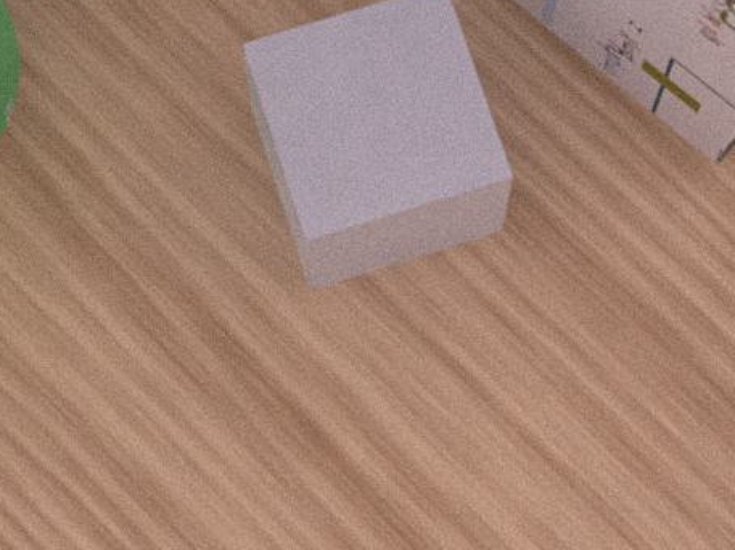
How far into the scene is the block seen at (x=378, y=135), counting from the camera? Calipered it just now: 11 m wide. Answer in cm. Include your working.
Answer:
11 m can't be right, so I'll go by the picture.
Actual size ≈ 4.7 cm
Opposite edges: (272, 168), (487, 101)
Size in the image = √((487 - 272)² + (168 - 101)²) = 225 px
Focal length ≈ 2660 px
Depth = focal length · actual size / size in the image = 2660 · 4.7 / 225 = 55.6 cm
